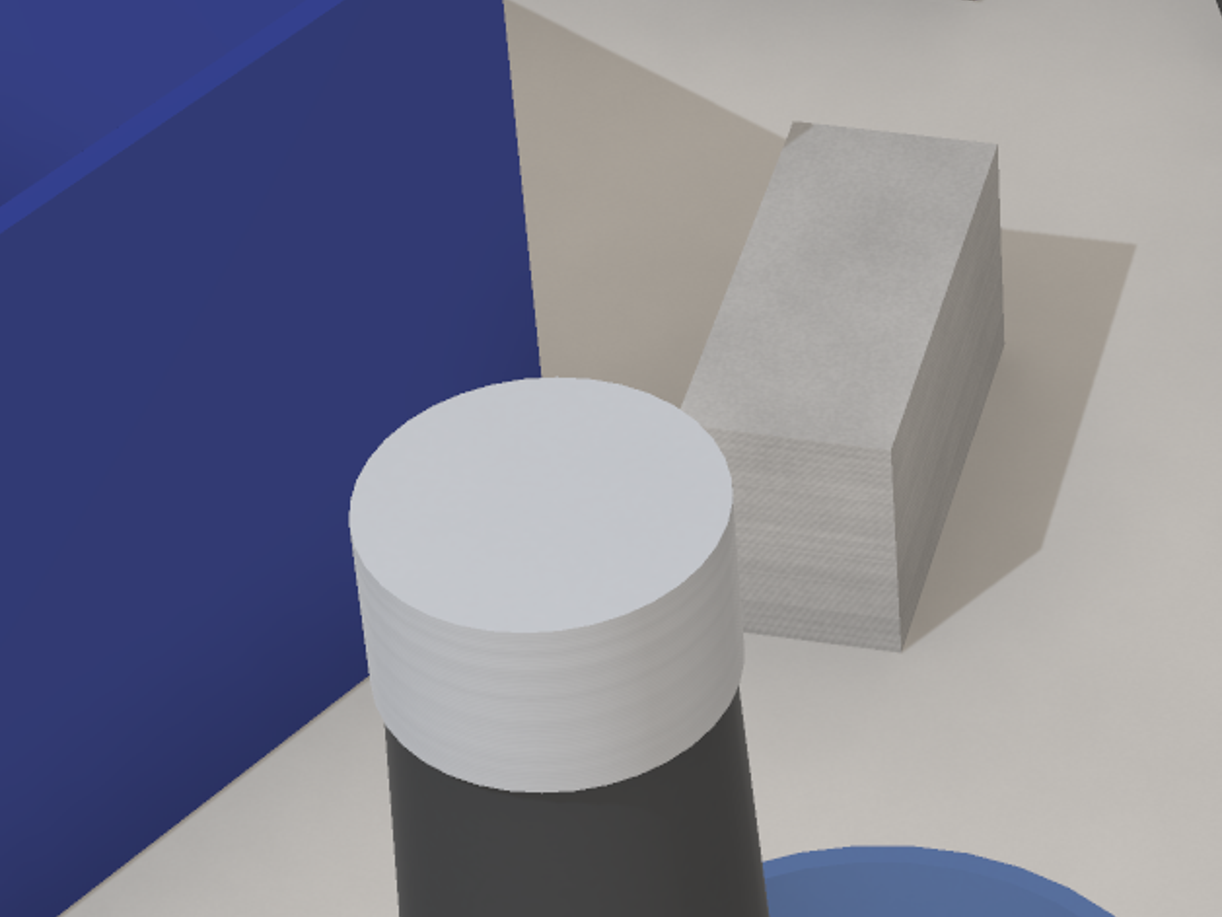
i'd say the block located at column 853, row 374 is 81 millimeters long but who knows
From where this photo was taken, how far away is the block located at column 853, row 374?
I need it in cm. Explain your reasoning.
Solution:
Real span ≈ 8.4 cm
Opposite edges: (756, 633), (922, 137)
Apparent span = sqrt((922 - 756)^2 + (633 - 137)^2) = 523 px
Focal length ≈ 5850 px
Distance from the camera = focal length * real span / apparent span = 5850 * 8.4 / 523 = 94.0 cm
